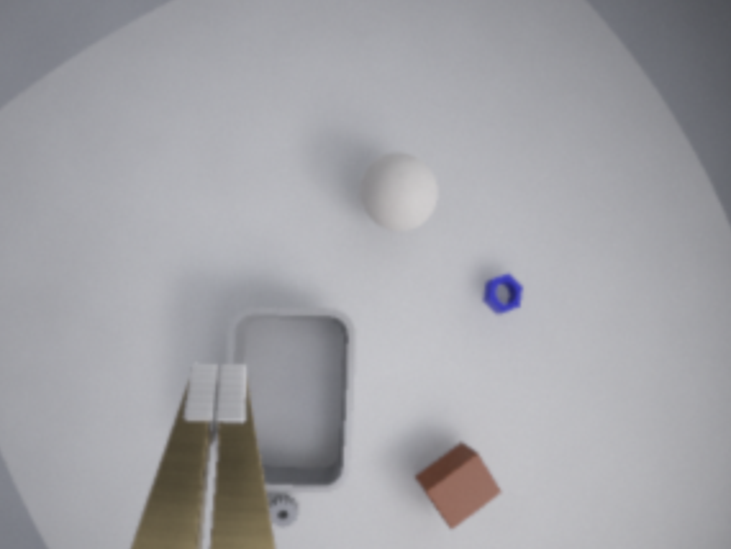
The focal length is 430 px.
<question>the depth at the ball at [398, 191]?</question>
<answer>The camera is 33.4 centimetres from the ball at [398, 191].</answer>
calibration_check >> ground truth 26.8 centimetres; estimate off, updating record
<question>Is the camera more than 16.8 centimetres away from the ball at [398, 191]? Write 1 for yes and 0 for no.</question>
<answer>1</answer>
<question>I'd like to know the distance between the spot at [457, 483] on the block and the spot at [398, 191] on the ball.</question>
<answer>19 centimetres</answer>
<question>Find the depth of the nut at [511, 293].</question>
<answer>That's 31.5 centimetres.</answer>
